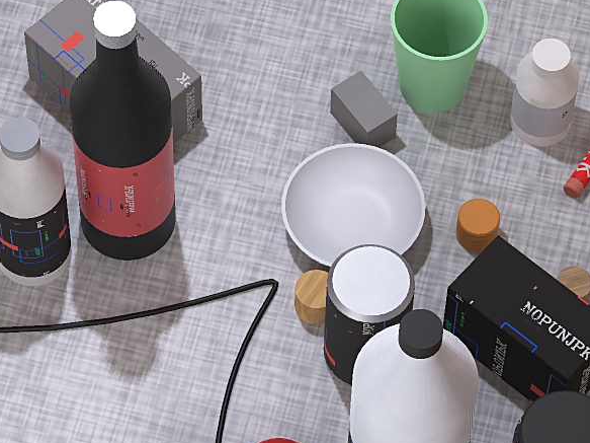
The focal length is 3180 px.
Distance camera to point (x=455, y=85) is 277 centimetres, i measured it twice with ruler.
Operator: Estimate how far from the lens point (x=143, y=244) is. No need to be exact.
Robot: approx. 272 centimetres
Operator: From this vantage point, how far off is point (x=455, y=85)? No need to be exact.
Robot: 277 centimetres
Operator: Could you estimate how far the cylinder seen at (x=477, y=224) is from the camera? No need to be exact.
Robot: approx. 272 centimetres
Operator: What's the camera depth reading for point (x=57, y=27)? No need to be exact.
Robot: approx. 276 centimetres
